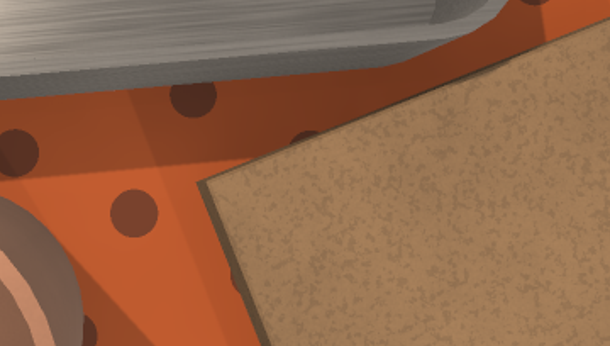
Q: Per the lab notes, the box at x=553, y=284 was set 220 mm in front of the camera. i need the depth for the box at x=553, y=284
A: 220 mm
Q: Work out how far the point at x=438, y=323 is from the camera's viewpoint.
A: 213 mm
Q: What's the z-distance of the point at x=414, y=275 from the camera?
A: 212 mm
